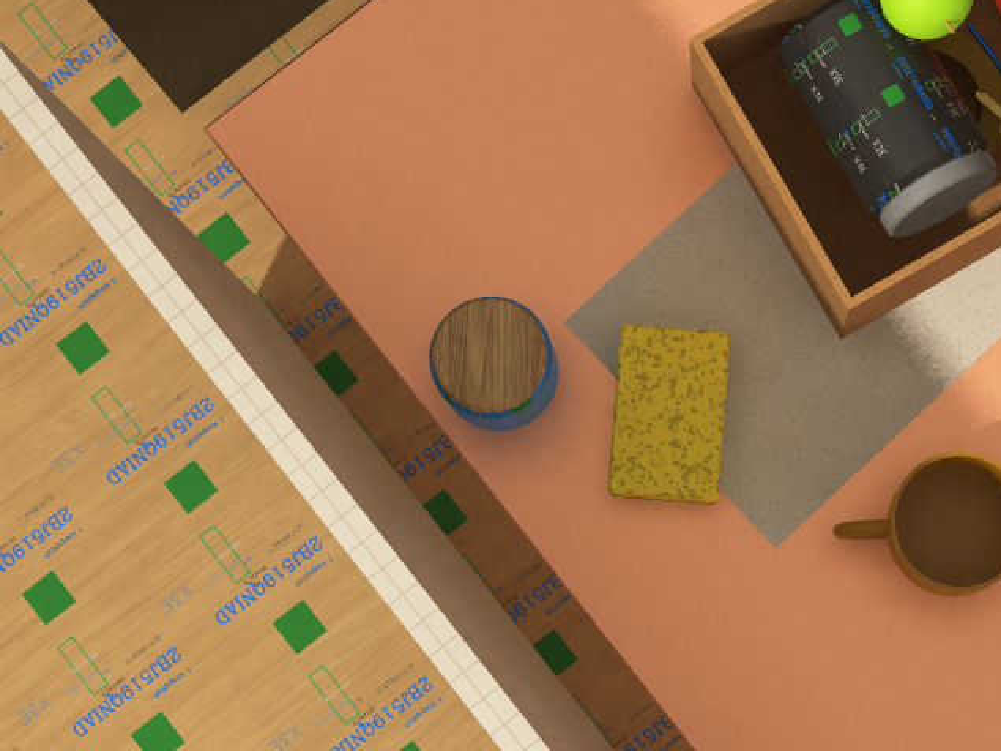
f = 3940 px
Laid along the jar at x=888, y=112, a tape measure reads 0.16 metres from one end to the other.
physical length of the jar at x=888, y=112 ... 0.16 metres.
